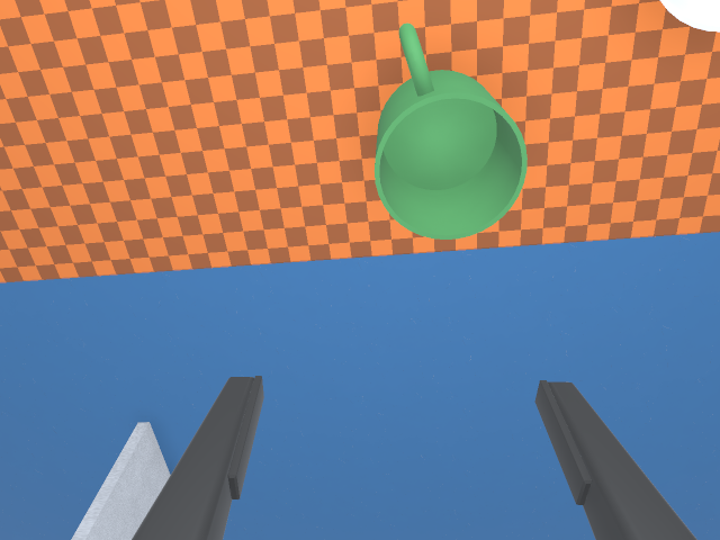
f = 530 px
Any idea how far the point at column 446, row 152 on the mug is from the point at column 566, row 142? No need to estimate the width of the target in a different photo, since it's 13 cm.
About 8.6 cm.
